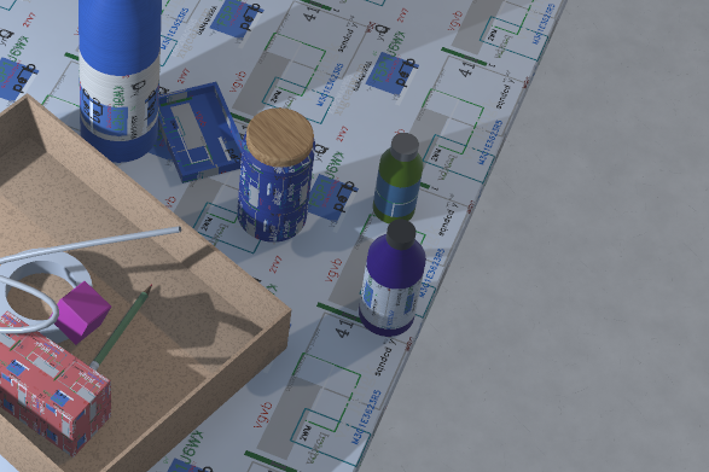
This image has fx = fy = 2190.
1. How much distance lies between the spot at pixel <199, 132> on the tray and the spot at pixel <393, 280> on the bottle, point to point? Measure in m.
0.35 m
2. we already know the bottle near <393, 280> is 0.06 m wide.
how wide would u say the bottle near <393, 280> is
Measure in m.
0.06 m
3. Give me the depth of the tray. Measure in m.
2.53 m
